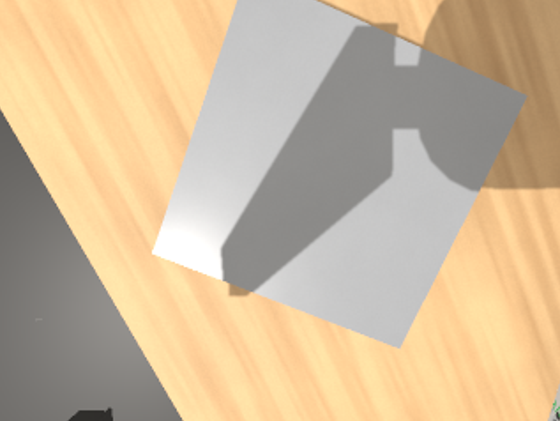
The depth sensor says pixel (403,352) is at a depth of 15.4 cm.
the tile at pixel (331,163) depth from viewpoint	14.2 cm
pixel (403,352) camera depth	15.4 cm
